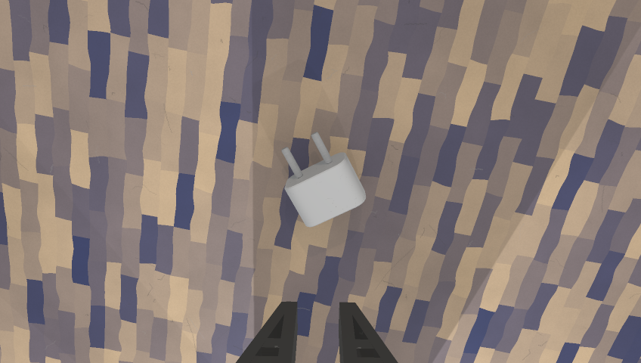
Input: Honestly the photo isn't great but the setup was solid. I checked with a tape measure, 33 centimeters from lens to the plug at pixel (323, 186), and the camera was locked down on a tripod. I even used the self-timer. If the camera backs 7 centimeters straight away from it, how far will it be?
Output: 40 centimeters
